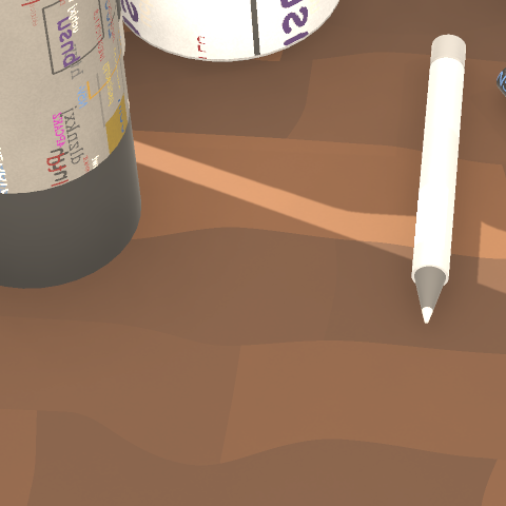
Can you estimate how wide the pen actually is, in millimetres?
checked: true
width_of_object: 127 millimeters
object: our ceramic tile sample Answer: About 10 millimeters
